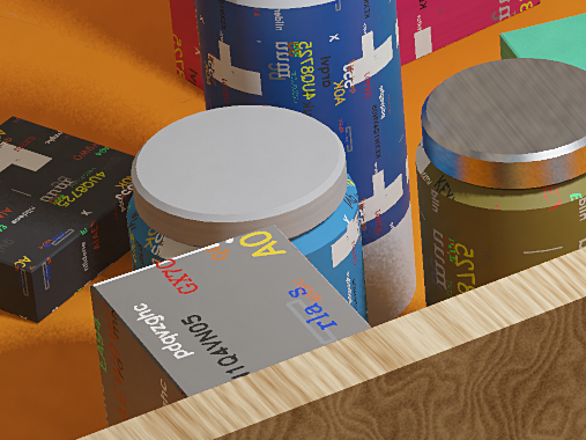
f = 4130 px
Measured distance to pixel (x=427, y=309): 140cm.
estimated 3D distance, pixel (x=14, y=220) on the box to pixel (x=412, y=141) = 23.1cm
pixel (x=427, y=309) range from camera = 140cm
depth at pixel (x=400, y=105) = 202.7cm
